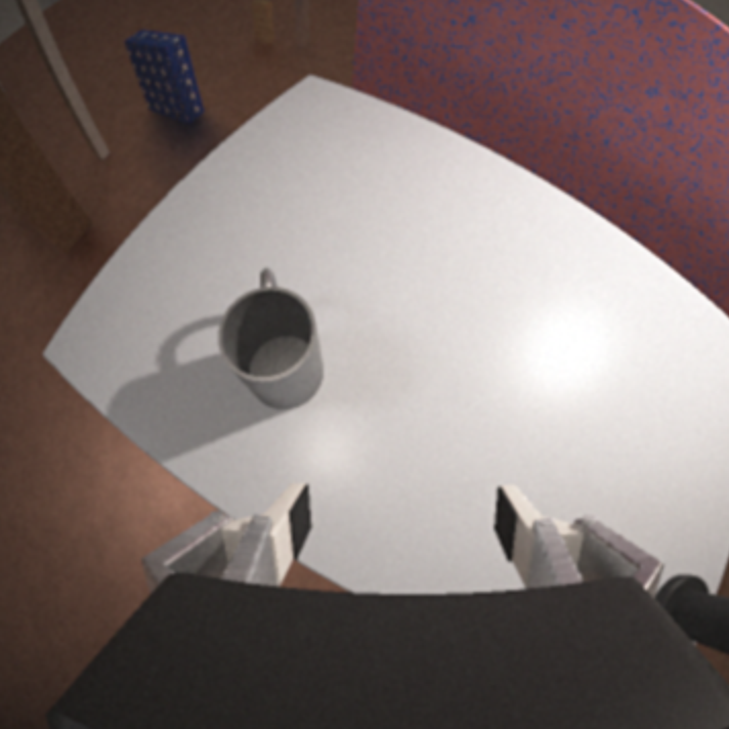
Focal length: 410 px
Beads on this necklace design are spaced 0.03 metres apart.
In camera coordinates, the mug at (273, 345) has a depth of 0.38 metres.
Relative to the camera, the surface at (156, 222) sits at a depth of 0.42 metres.
